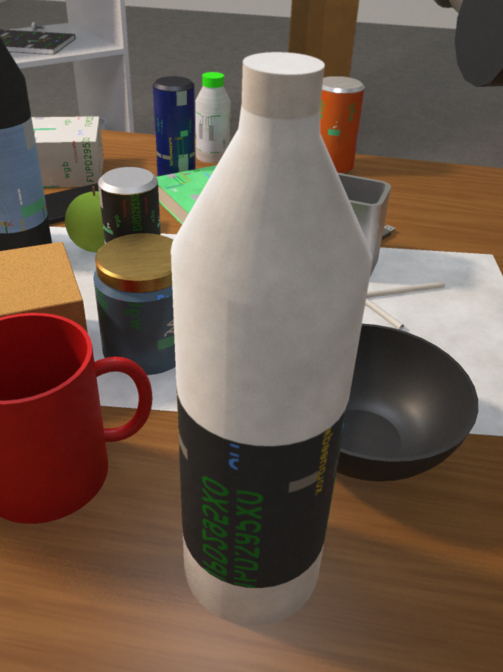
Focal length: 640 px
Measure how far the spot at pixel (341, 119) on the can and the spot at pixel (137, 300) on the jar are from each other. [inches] Approx. 19.5 inches
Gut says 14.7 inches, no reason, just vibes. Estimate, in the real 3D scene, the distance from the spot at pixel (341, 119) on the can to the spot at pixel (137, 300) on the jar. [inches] Approx. 19.5 inches
